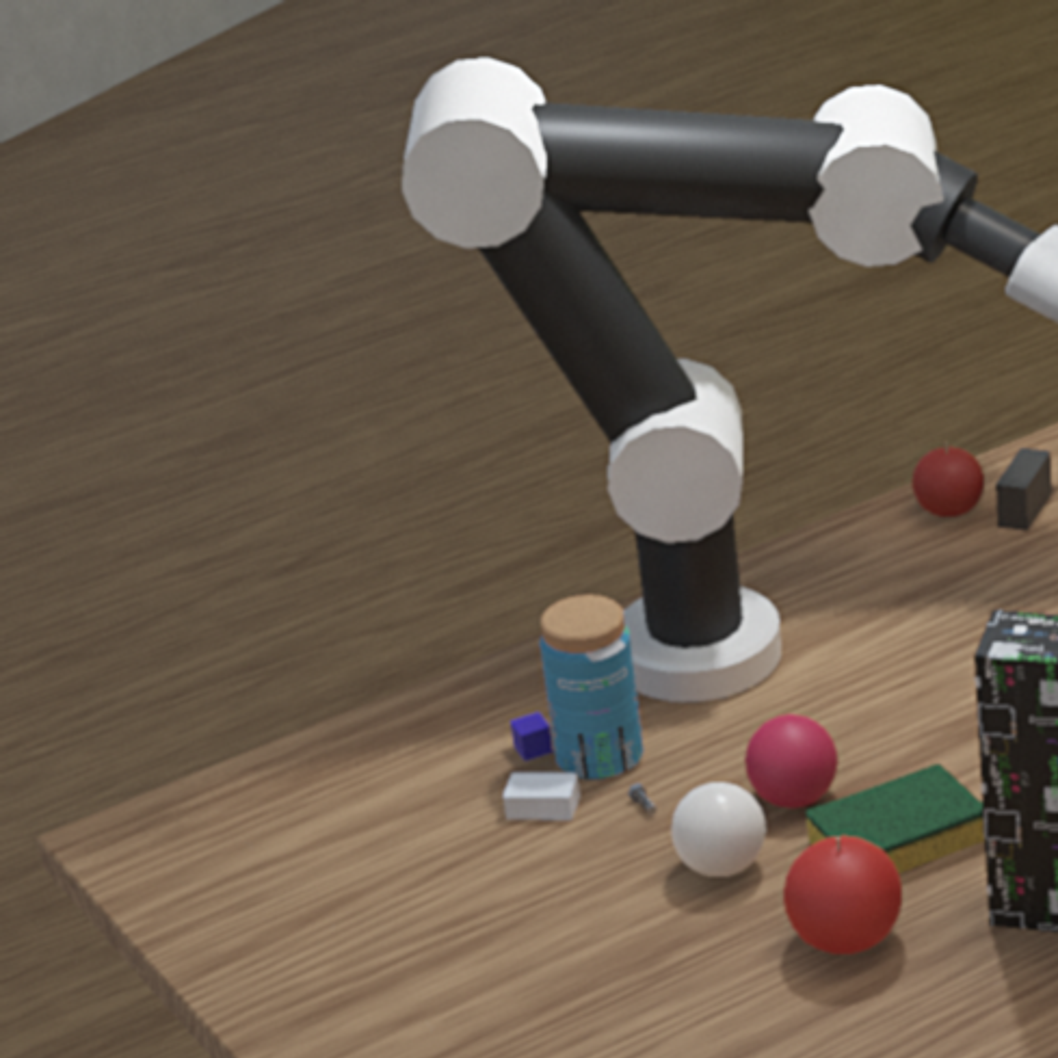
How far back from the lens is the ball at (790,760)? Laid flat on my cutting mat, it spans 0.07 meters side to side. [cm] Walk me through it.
Actual span ≈ 7.0 cm (given)
Edges: (745, 760), (836, 760)
Apparent span = 836 − 745 = 91 px
Focal length ≈ 3290 px
Depth = focal length × actual span / apparent span = 3290 × 7.0 / 91 = 253.1 cm
